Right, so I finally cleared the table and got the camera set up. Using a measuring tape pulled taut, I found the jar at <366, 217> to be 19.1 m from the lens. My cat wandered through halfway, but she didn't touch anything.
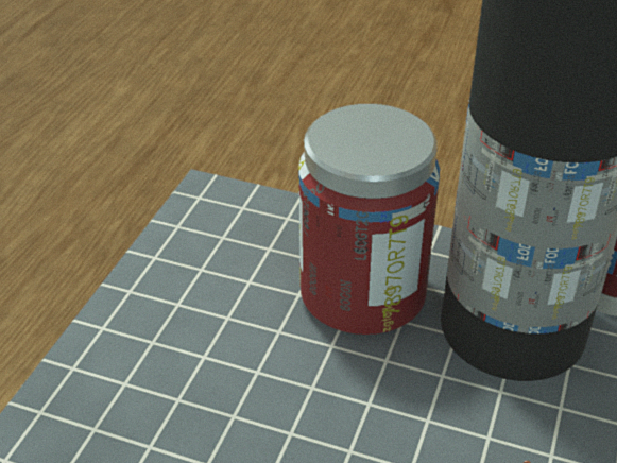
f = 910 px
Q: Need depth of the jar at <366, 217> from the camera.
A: 19.1 m can't be right. It looks like about 19.1 in.
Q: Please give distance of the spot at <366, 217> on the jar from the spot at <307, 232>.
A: About 1.8 in apart.
